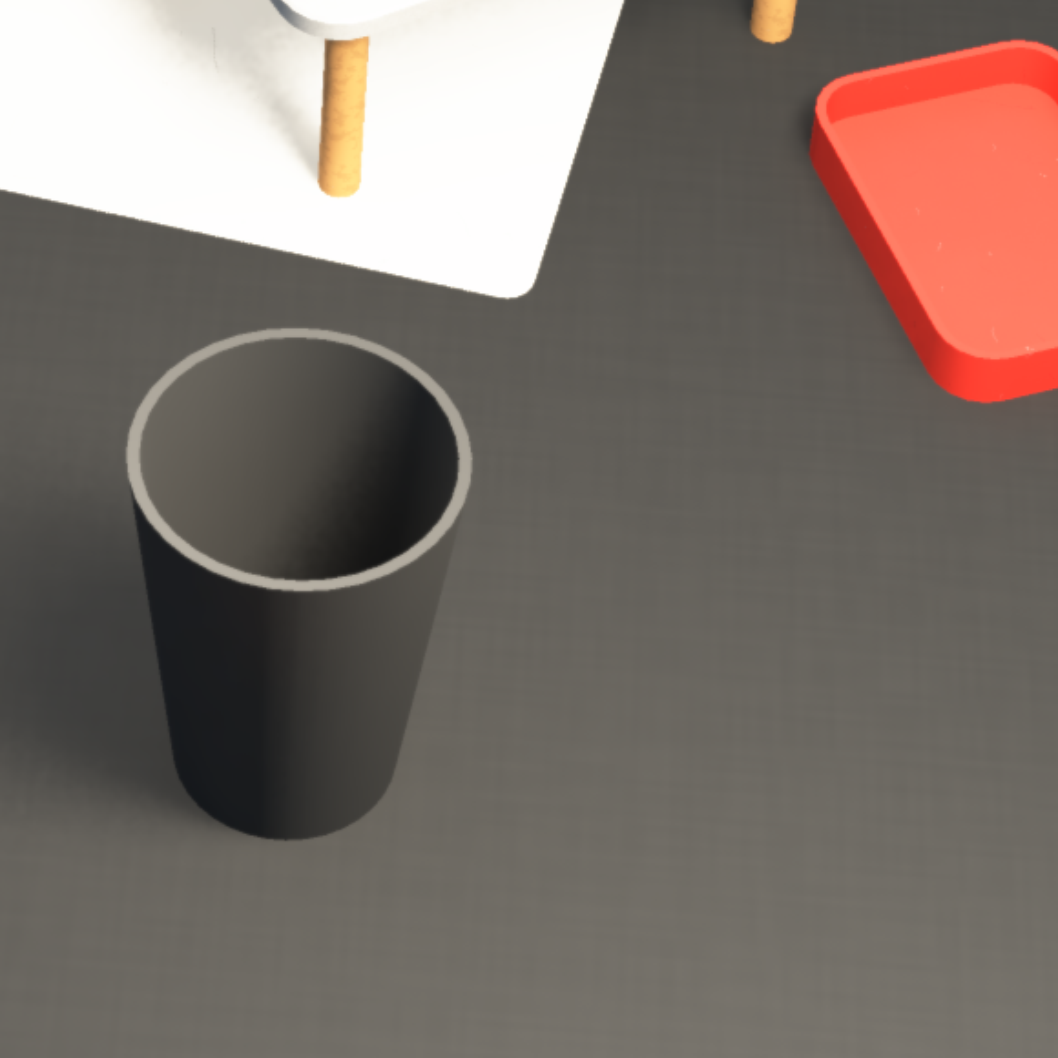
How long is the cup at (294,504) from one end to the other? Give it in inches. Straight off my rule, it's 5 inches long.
5 inches
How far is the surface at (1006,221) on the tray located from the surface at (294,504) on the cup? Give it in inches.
About 10.2 inches
